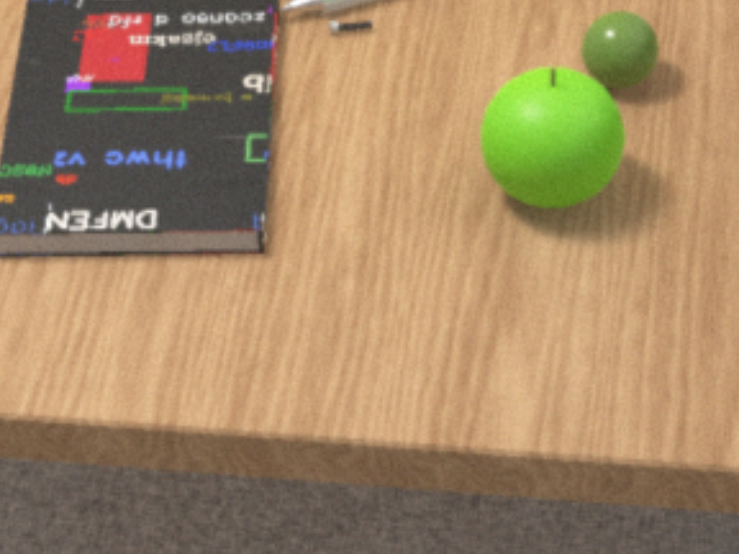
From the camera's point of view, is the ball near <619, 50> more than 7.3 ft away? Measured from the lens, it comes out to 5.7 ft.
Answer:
nope
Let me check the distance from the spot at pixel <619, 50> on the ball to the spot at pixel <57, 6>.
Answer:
1.1 ft
